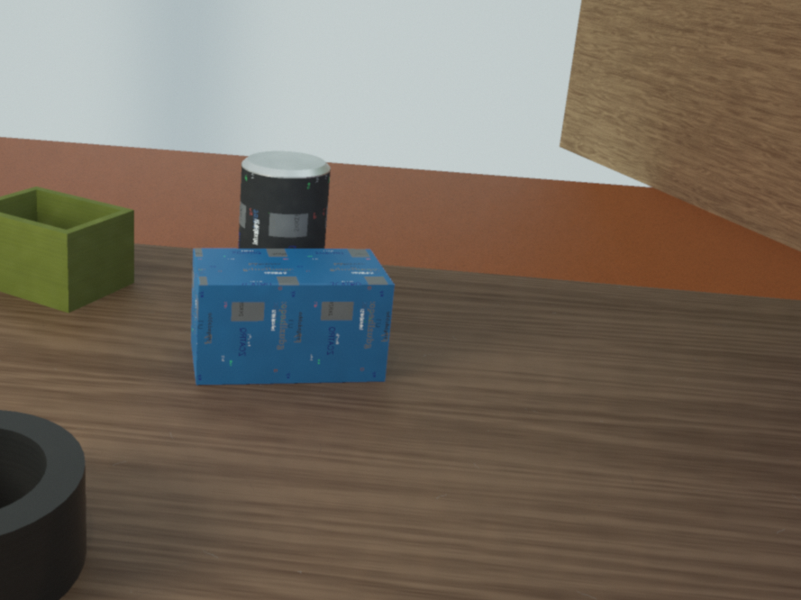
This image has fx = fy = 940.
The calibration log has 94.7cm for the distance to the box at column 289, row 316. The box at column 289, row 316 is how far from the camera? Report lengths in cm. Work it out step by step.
Distance from the camera ≈ 94.7 cm (as stated)
Answer: 94.7 cm
